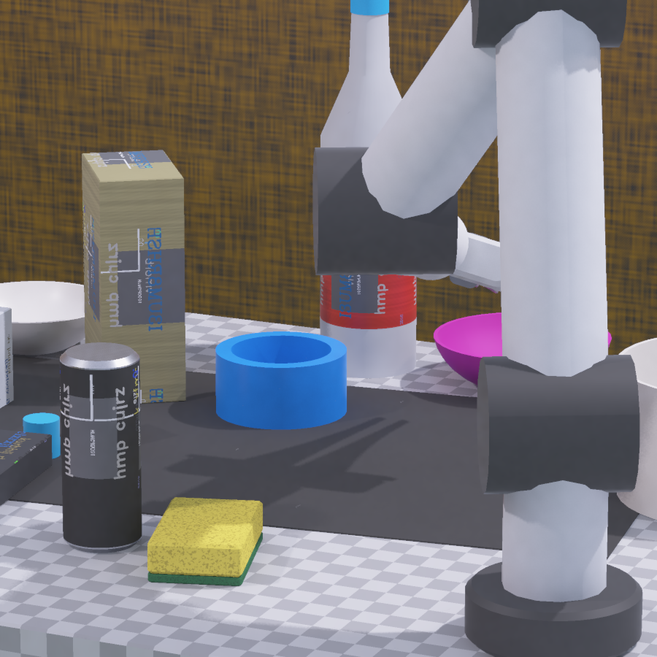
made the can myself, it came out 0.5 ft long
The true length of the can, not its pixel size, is 0.5 ft.
